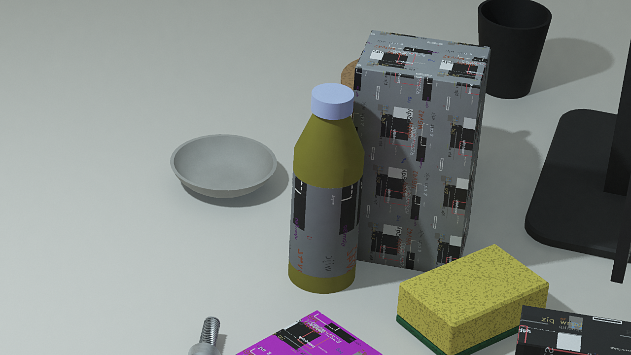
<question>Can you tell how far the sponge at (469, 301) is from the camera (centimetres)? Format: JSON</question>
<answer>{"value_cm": 105.9}</answer>
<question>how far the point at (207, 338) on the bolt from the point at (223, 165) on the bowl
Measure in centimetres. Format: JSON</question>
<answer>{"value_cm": 24.9}</answer>
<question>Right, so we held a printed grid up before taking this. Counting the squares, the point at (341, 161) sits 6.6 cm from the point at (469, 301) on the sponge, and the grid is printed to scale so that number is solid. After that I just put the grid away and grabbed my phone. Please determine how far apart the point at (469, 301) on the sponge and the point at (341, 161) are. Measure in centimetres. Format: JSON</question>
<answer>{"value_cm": 6.6}</answer>
